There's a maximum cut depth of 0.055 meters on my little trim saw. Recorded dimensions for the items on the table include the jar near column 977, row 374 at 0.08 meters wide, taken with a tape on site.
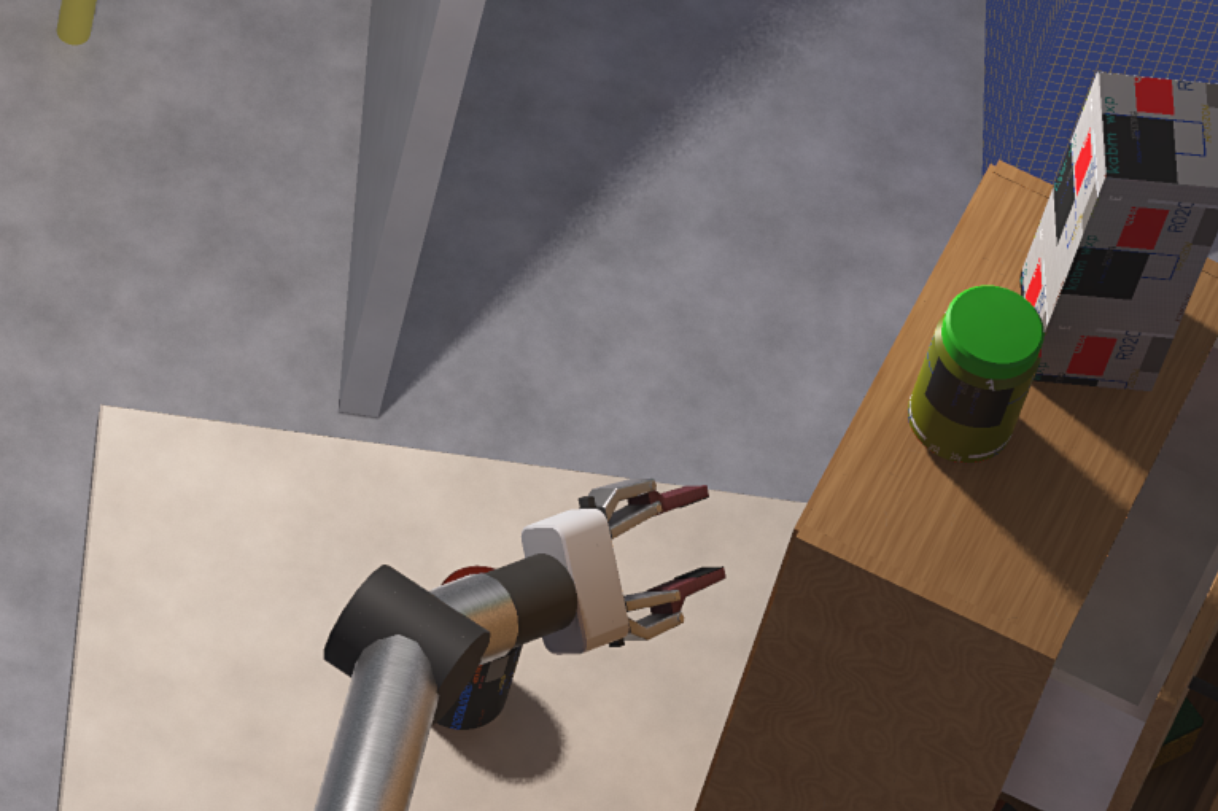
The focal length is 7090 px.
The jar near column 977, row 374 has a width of 0.08 meters.
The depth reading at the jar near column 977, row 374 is 5.3 meters.
